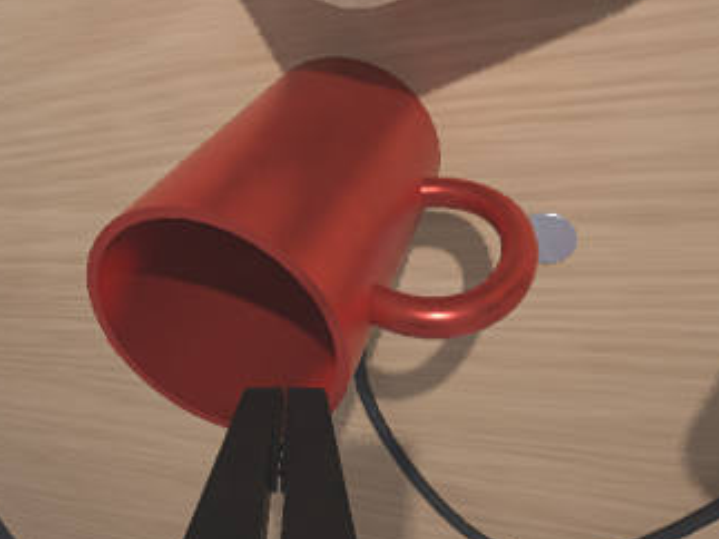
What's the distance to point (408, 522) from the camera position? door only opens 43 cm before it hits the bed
roughly 35.3 cm
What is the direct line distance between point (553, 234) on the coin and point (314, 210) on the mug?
roughly 10.8 cm
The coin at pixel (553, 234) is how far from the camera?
roughly 22.1 cm
